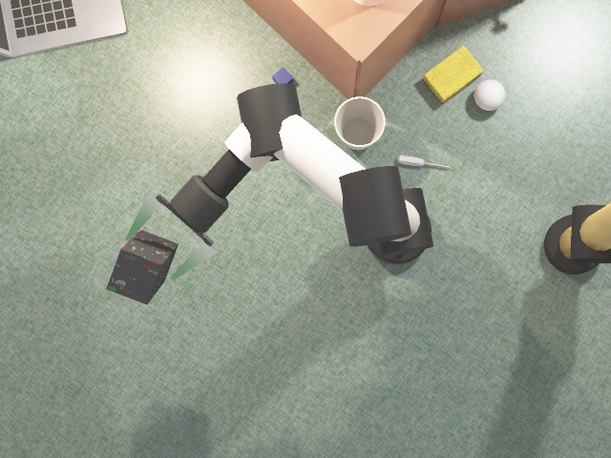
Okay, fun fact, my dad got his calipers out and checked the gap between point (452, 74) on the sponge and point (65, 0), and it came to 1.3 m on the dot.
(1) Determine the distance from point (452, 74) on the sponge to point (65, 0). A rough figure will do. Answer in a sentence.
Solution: It's 1.3 m, as stated.
